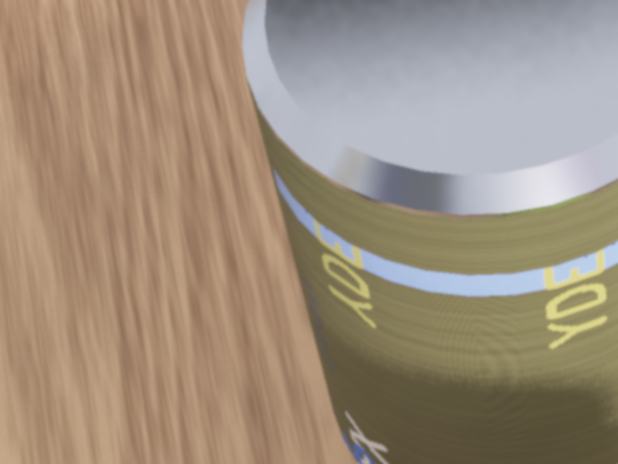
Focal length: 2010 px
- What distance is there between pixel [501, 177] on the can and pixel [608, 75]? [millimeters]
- 23 millimetres
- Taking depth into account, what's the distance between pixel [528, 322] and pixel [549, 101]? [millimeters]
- 37 millimetres
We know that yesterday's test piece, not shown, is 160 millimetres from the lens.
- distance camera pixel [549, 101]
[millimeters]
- 287 millimetres
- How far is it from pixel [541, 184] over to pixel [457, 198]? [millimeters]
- 12 millimetres
